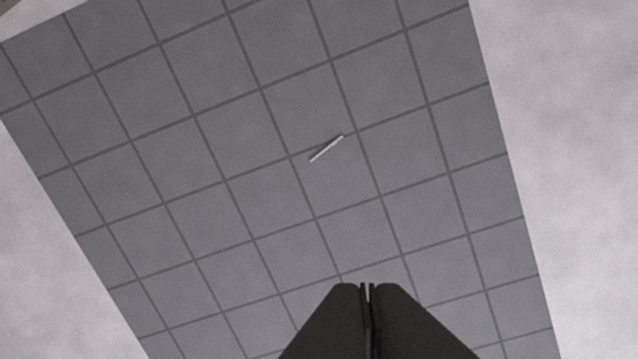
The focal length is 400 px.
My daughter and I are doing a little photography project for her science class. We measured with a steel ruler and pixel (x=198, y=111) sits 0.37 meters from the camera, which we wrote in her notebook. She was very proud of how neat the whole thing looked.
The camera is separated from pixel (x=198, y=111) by 0.37 meters.
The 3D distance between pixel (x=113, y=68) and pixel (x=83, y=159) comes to 0.095 meters.
